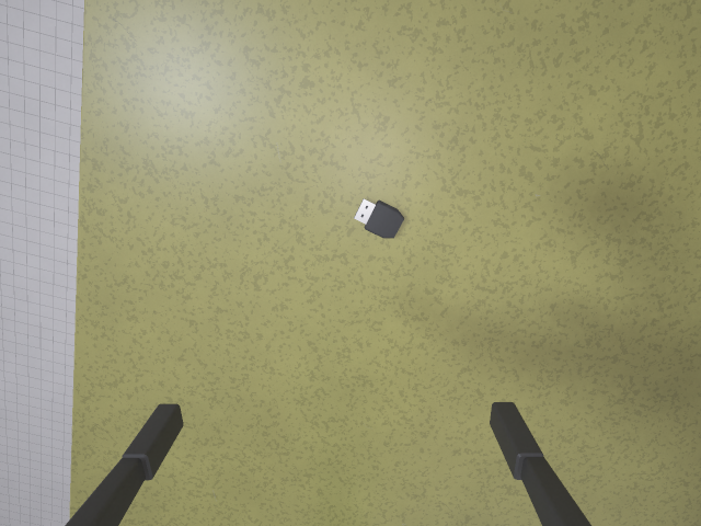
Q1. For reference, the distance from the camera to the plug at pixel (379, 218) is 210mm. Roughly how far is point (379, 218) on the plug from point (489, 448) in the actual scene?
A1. 178mm

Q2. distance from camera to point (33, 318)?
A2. 1051mm

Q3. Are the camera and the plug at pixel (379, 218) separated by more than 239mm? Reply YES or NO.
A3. NO

